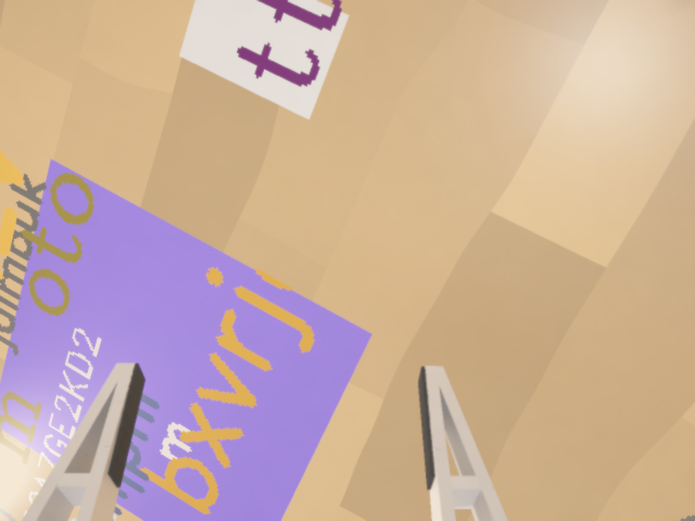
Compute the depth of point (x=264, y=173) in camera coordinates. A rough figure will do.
about 7 in
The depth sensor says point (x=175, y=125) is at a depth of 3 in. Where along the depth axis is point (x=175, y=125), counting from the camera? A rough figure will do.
3 in
